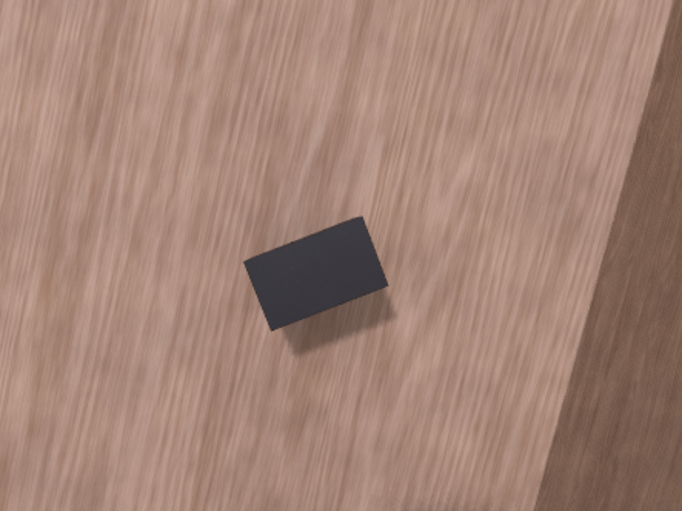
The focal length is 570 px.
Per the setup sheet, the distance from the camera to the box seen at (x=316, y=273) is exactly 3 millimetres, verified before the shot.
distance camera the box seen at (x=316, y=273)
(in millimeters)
That 3 millimetres doesn't fit this picture. I'd estimate 322 millimetres.
